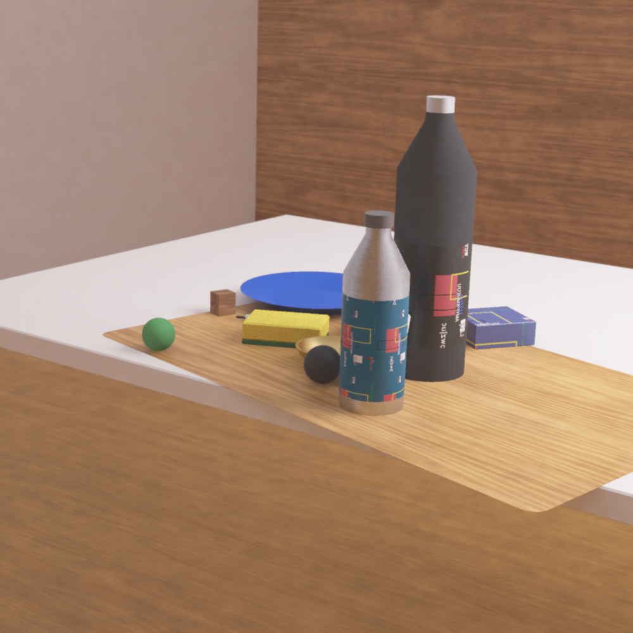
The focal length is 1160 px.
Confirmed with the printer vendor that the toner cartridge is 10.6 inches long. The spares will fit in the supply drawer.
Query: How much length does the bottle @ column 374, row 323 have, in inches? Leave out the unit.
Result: 8.2
